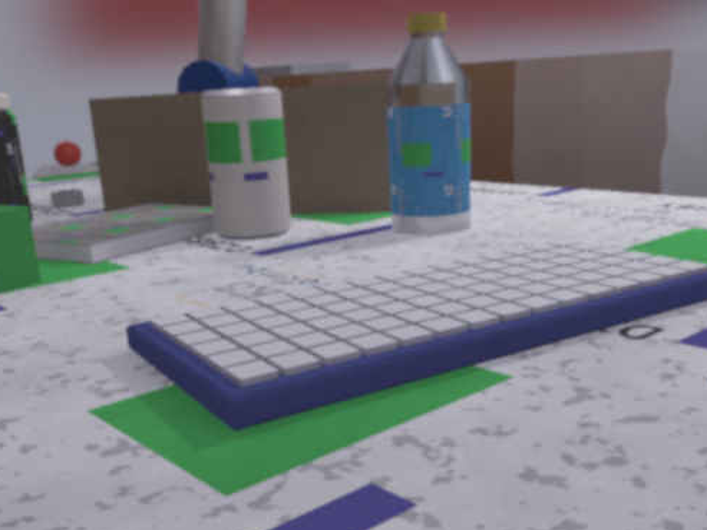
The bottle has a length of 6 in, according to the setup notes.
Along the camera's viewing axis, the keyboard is 13 in out.
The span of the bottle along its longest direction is 6 in.
